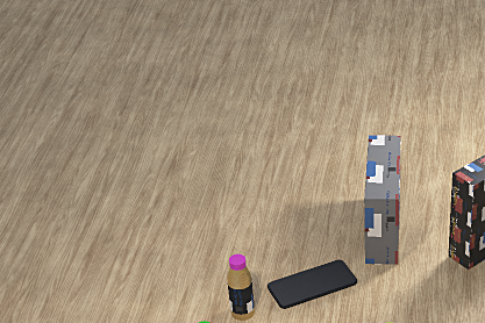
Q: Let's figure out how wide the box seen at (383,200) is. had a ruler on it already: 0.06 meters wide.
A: 0.06 meters
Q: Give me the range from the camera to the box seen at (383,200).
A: It's 2 meters away.
